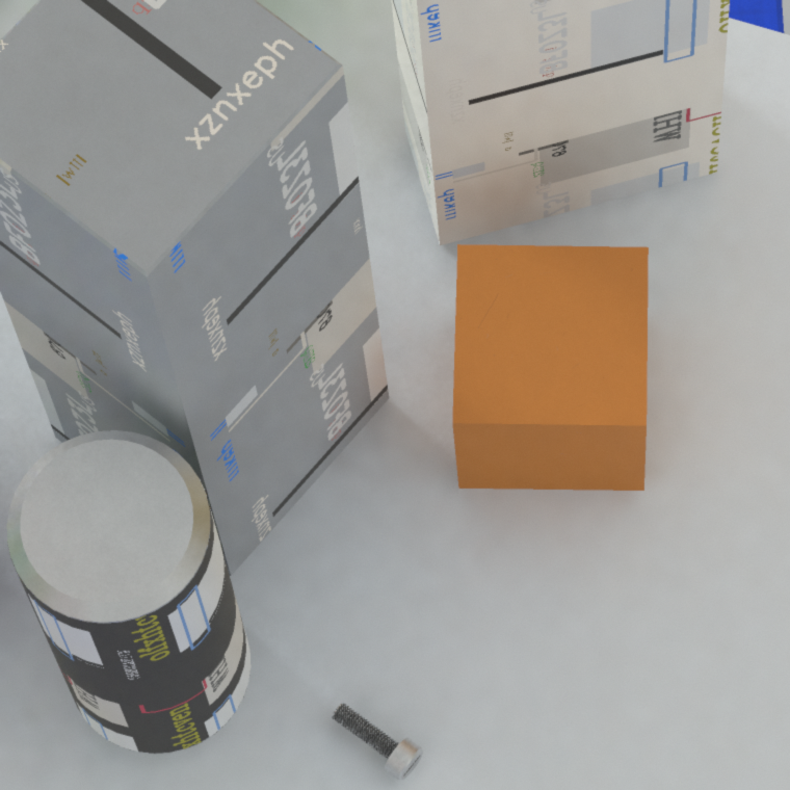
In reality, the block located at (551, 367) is 5.5 cm wide.
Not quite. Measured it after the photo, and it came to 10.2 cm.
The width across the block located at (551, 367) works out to 10.2 cm.
